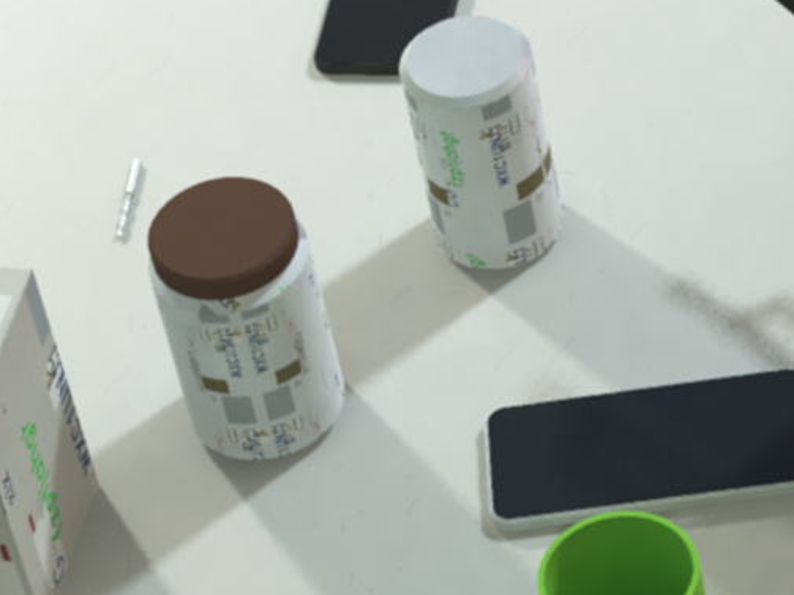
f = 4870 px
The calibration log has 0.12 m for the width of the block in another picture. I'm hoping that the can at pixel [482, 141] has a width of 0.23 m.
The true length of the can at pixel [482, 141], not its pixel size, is 0.13 m.
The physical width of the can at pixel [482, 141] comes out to 0.06 m.
